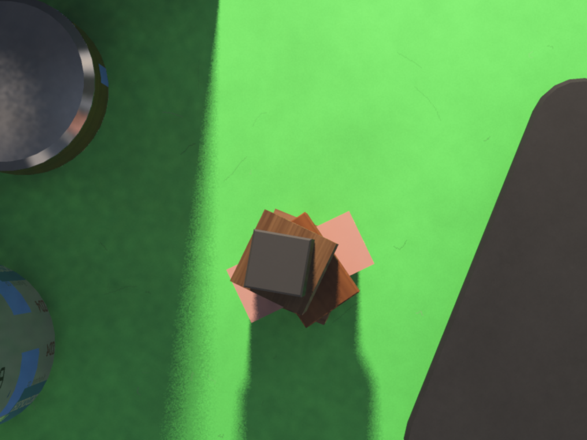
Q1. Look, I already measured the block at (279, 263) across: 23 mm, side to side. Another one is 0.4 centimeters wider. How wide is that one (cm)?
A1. 2.7 centimeters

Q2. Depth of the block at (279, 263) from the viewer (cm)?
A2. ~38.4 centimeters

